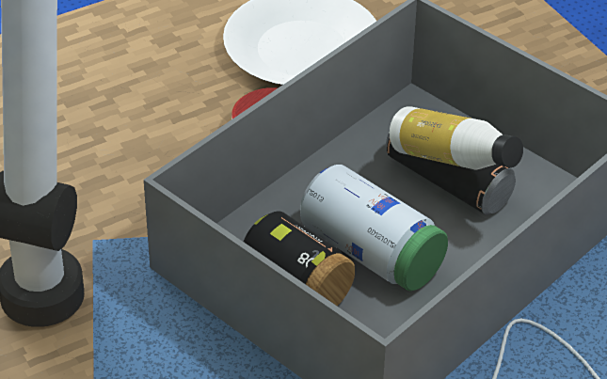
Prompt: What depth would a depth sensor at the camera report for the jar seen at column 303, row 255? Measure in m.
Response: 1.56 m

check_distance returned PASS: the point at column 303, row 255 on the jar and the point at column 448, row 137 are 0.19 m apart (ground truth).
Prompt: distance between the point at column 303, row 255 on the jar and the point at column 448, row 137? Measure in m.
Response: 0.19 m

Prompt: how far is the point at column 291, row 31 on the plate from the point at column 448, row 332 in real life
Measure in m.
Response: 0.55 m

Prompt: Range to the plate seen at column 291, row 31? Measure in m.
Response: 1.95 m

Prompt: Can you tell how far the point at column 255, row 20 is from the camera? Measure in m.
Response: 1.95 m

